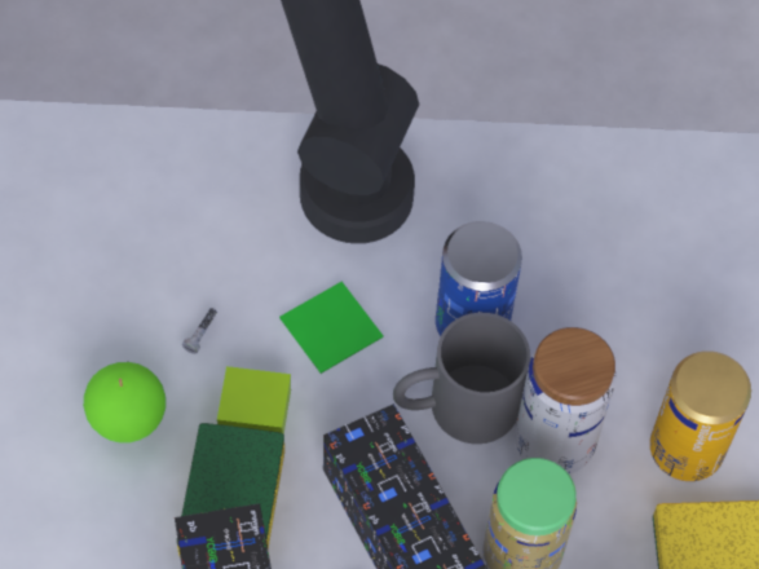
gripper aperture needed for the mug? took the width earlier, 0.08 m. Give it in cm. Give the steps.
True size = 8.0 cm (your figure)
There's nothing to calculate: the width is 8.0 cm.
